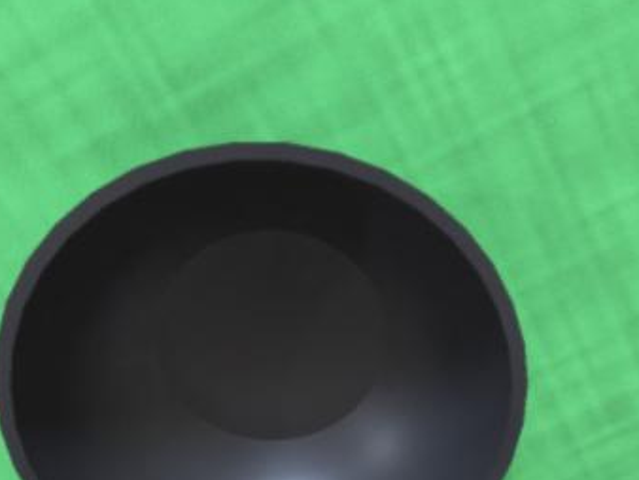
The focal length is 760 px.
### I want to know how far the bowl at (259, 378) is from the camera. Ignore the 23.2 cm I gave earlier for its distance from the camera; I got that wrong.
~17 cm

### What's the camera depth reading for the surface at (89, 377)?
~15.8 cm

